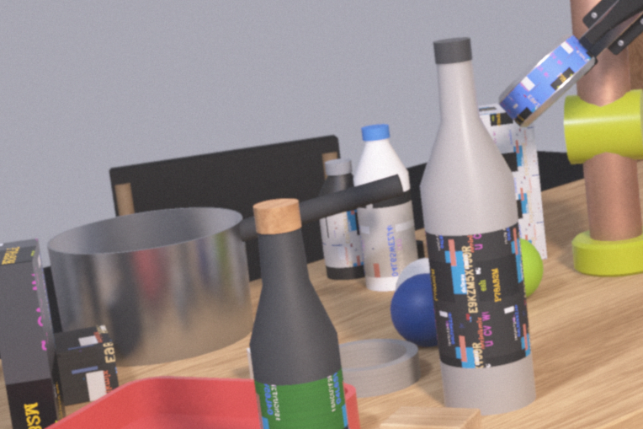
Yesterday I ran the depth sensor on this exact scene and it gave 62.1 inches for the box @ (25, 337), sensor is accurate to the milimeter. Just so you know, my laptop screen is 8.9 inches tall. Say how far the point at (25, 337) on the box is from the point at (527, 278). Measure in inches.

About 24.8 inches.

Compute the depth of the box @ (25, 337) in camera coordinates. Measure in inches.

62.1 inches.

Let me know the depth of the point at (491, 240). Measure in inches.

About 59.8 inches.

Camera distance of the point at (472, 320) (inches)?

About 60.4 inches.

